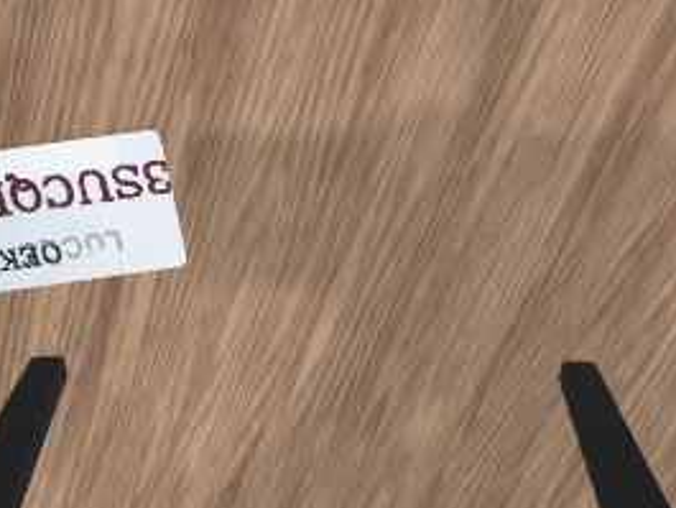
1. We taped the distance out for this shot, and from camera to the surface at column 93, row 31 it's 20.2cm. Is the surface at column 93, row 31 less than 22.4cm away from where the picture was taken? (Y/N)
Y
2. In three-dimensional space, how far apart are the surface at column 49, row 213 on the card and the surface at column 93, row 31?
approximately 5.5cm
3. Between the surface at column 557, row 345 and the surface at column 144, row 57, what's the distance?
approximately 15.9cm
